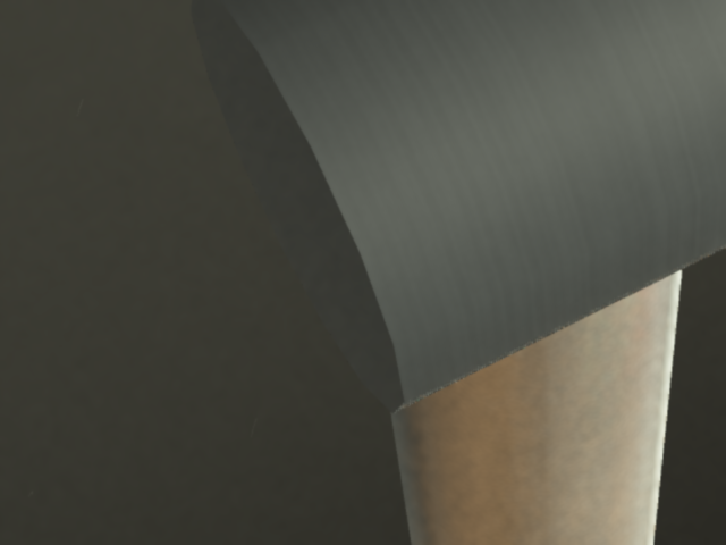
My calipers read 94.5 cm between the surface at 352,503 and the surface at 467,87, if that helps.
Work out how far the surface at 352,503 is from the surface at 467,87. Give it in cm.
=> 94.5 cm, as you mentioned.
